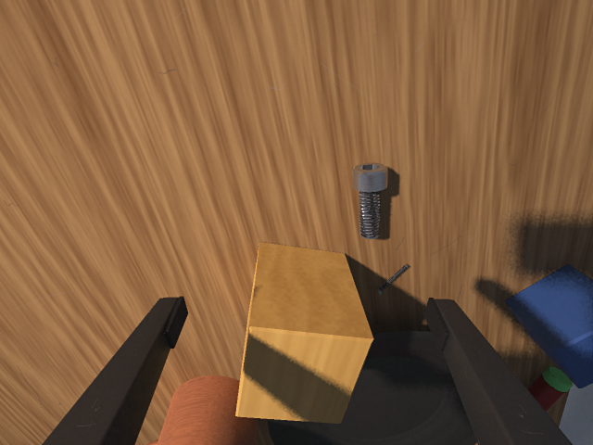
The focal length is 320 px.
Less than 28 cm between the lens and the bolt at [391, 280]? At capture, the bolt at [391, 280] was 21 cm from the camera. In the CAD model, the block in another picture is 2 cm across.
Yes.
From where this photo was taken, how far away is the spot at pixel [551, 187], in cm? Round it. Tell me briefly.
19 cm from the camera.
